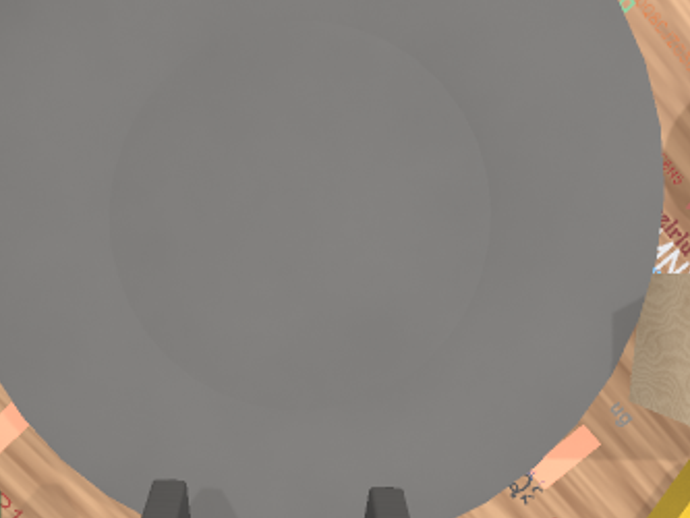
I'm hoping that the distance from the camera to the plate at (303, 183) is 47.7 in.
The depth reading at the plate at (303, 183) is 7 in.
